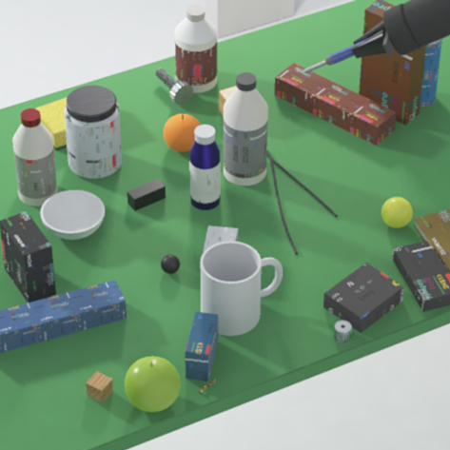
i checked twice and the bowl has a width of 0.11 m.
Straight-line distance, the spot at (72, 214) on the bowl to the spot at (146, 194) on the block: 0.14 m.
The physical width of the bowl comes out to 0.11 m.
